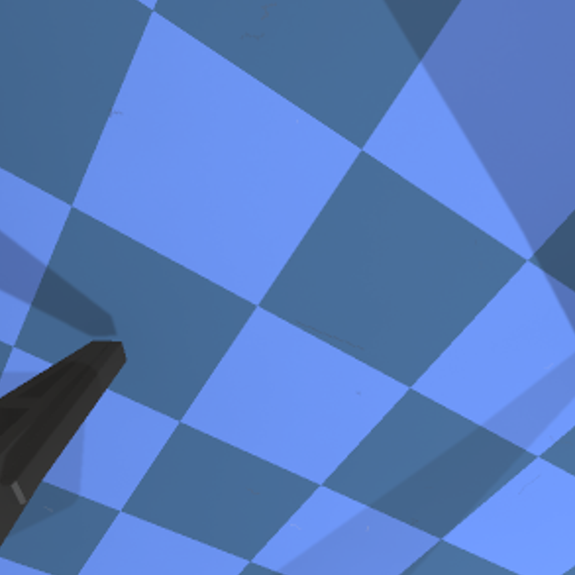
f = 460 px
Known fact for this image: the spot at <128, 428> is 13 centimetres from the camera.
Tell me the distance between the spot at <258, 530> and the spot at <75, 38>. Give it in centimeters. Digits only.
13
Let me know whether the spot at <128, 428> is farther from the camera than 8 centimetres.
yes
